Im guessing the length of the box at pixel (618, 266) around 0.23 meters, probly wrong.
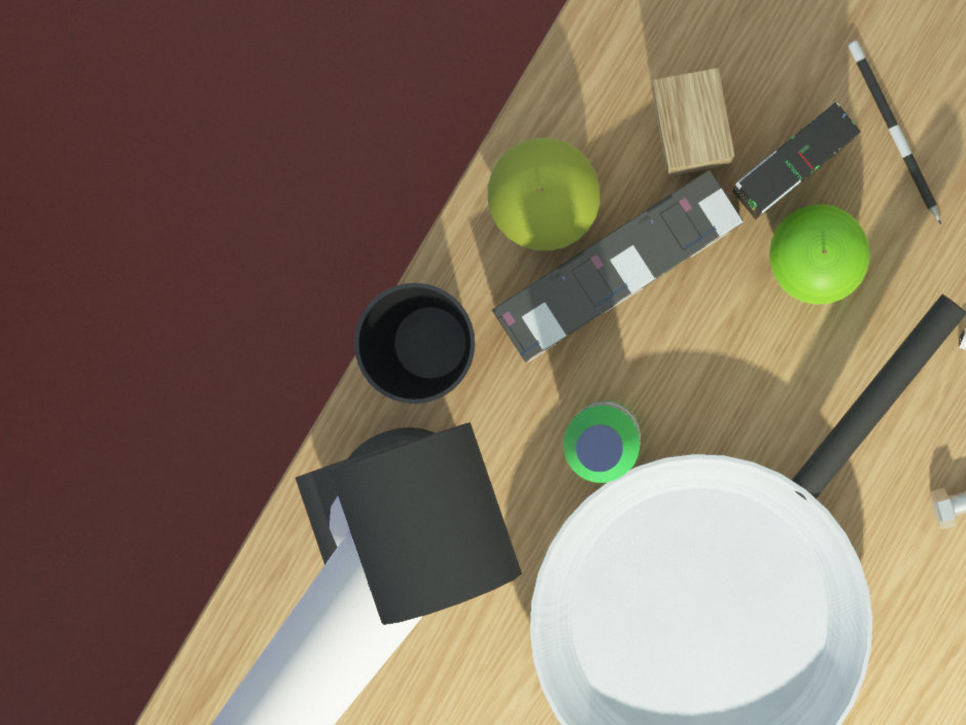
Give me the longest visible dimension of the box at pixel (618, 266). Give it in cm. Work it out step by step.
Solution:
Depth: about 122.2 cm
Edges: (509, 336), (726, 196)
Apparent size = sqrt((726 - 509)^2 + (336 - 196)^2) = 258 px
Focal length: about 1730 px
Physical size = depth * apparent size / focal length = 122.2 * 258 / 1730 = 18.2 cm
